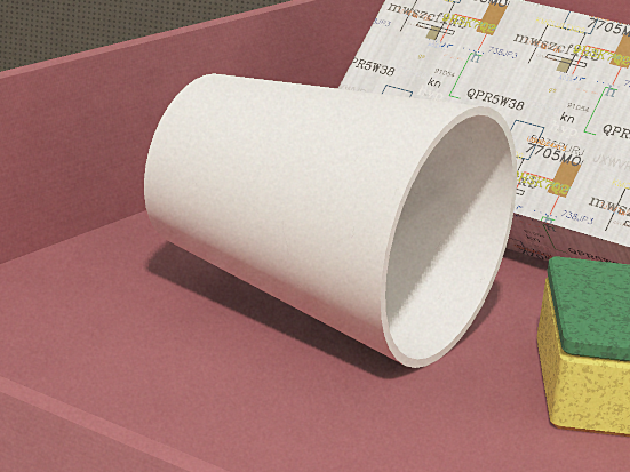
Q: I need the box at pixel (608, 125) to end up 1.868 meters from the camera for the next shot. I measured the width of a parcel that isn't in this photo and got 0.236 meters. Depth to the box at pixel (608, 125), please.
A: 0.692 meters.
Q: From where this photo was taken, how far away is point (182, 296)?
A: 0.646 meters.
